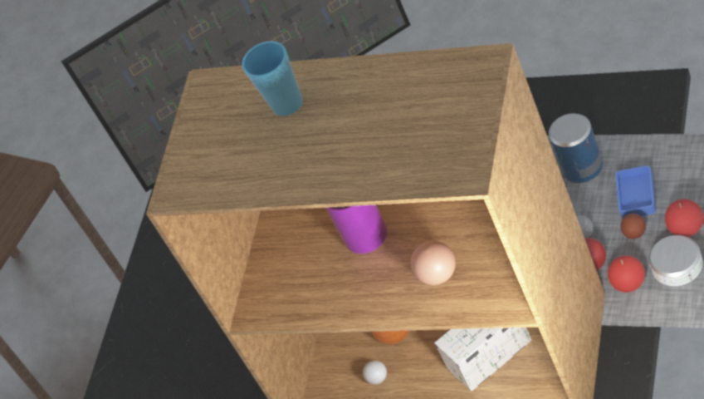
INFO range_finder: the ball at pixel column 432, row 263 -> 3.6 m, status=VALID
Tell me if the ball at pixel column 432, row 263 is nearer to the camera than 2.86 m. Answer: No.
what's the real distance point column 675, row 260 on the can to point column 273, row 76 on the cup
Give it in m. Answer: 1.1 m.
